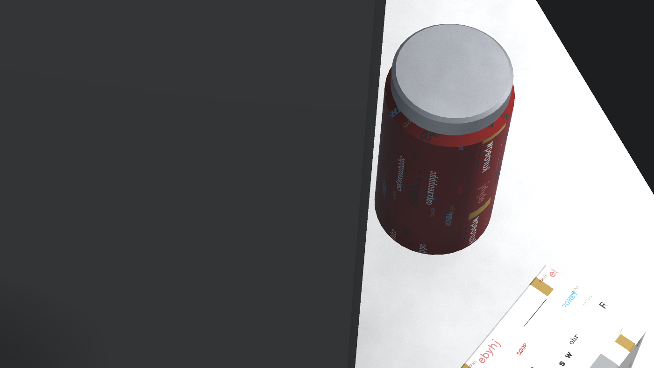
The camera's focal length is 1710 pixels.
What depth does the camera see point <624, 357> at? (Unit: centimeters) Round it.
89cm from the camera.
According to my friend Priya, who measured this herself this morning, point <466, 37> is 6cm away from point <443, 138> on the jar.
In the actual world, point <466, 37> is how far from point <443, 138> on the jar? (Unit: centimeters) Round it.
It's 6cm.
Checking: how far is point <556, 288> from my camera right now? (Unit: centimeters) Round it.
The camera is 96cm from point <556, 288>.
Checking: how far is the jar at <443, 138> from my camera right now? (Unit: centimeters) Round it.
The camera is 94cm from the jar at <443, 138>.
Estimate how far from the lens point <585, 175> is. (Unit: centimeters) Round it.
109cm from the camera.
